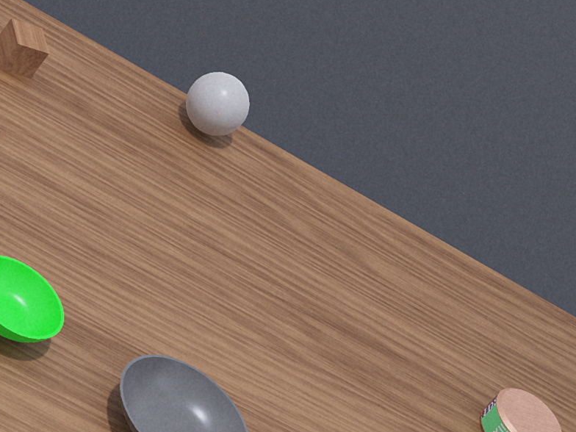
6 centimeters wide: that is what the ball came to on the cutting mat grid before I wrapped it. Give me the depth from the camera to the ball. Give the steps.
Real span ≈ 6.0 cm (from the question)
Edge pixels: (189, 117), (245, 89)
Span in the image = sqrt((245 - 189)^2 + (117 - 89)^2) = 63 px
Focal length ≈ 3040 px
Depth = focal length * real span / span in the image = 3040 * 6.0 / 63 = 289.5 cm
